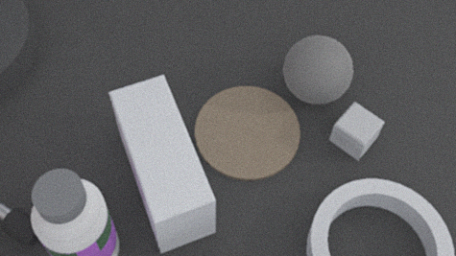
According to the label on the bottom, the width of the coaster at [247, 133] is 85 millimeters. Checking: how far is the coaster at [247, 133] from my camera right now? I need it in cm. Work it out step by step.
Actual span: about 8.5 cm (given)
Edge pixels: (195, 133), (300, 133)
Span in pixels = 300 - 195 = 105 px
Focal length: about 600 px
Distance from the camera = focal length * actual span / span in pixels = 600 * 8.5 / 105 = 48.6 cm
